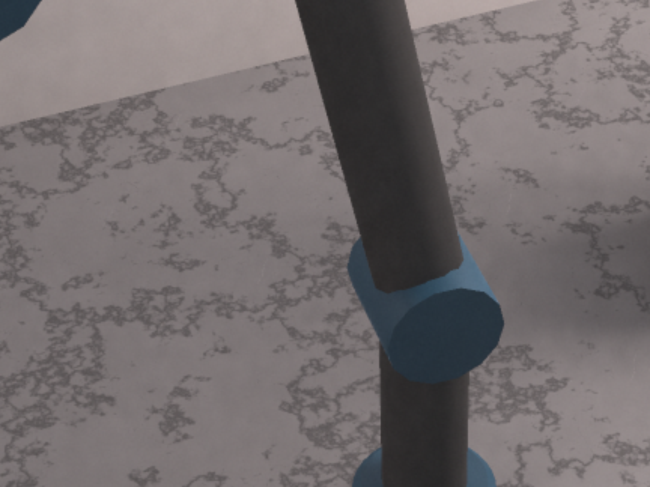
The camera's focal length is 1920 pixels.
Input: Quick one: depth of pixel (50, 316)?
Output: It's 106.2 centimetres away.
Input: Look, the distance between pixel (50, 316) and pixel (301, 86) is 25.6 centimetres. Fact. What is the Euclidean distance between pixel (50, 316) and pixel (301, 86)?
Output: Using the given value, 25.6 centimetres.
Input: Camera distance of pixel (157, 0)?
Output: 119.8 centimetres.
